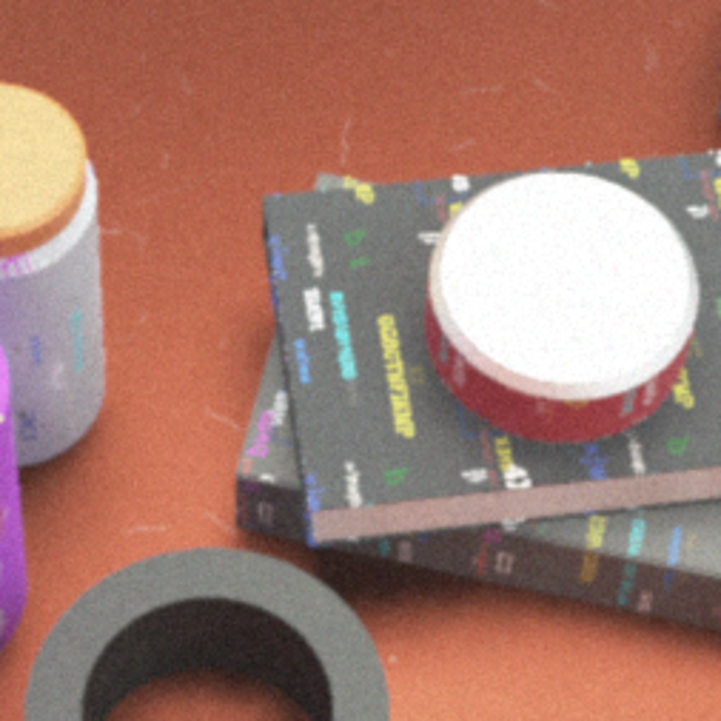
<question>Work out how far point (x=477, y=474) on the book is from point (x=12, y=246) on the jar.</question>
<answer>Approximately 16.4 centimeters.</answer>
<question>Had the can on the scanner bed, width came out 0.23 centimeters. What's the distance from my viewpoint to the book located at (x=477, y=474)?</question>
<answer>Approximately 100.4 centimeters.</answer>
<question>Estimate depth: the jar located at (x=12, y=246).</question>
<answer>Approximately 96.1 centimeters.</answer>
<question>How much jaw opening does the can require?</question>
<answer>It looks closer to 8.4 centimeters, so I'd double-check that 0.23 centimeters.</answer>
